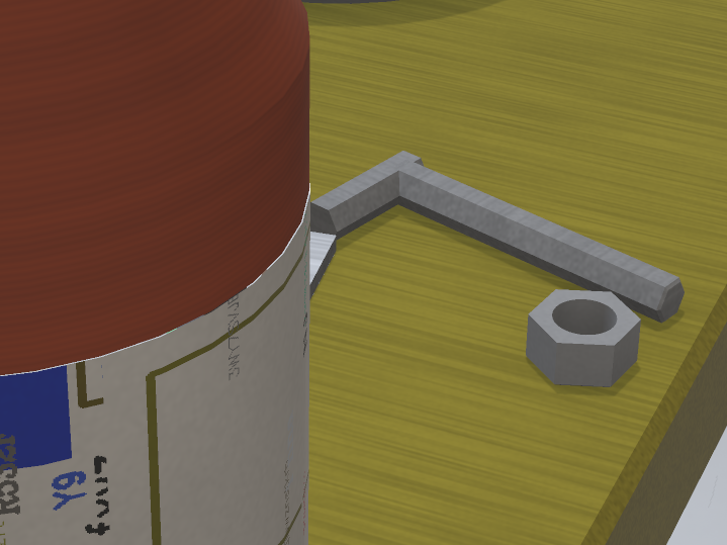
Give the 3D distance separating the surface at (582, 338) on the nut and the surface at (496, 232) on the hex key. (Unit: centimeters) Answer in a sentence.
The segment joining the surface at (582, 338) on the nut and the surface at (496, 232) on the hex key has a length of 3.3 centimeters.
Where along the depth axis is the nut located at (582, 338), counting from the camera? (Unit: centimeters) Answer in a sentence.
The distance from the camera to the nut located at (582, 338) is 29.8 centimeters.
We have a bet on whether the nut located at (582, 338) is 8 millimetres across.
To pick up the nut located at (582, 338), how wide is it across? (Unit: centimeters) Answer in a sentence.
Width-wise, the nut located at (582, 338) comes in at 1.5 centimeters.
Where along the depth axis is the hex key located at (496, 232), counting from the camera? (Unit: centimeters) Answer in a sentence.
The distance from the camera to the hex key located at (496, 232) is 32.7 centimeters.
